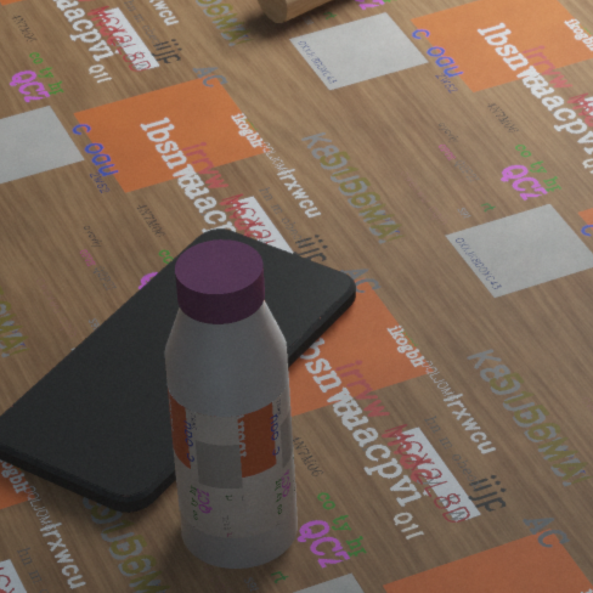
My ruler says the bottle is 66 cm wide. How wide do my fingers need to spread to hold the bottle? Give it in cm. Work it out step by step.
66 cm can't be right, so I'll go by the picture.
Distance from the camera ≈ 101.1 cm
Edge pixels: (169, 409), (289, 399)
Span in pixels = √((289 - 169)² + (409 - 399)²) = 120 px
Focal length ≈ 2920 px
Real span = distance from the camera × span in pixels / focal length = 101.1 × 120 / 2920 = 4.2 cm
